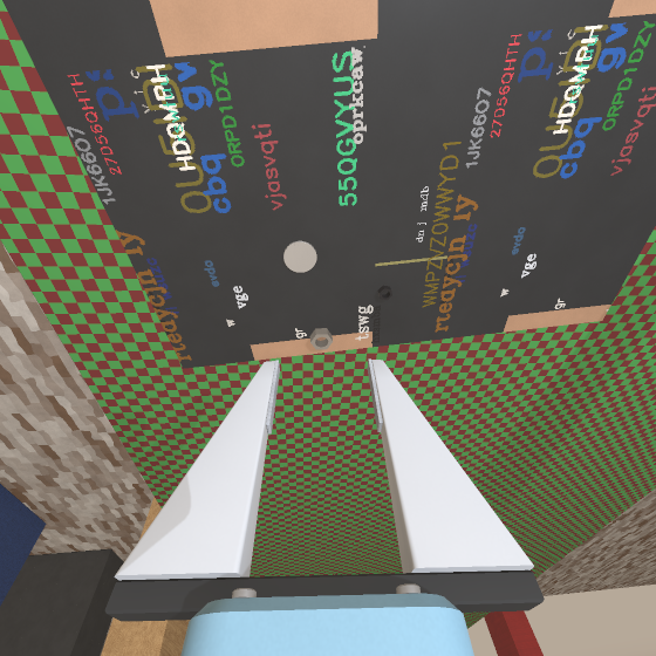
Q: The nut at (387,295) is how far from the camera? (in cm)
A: ~24.7 cm
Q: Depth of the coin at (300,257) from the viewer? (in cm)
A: ~22.2 cm
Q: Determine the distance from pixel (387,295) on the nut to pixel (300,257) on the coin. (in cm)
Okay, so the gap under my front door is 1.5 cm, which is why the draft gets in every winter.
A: ~7.3 cm
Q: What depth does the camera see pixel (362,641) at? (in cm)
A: ~5.8 cm
